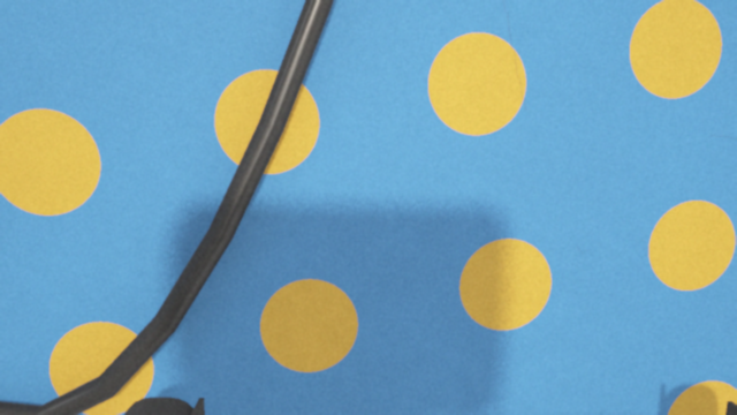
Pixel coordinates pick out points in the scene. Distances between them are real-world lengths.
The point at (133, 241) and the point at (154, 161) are 17mm apart.
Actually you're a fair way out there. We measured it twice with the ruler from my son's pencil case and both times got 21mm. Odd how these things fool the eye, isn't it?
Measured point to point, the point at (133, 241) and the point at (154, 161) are 21mm apart.
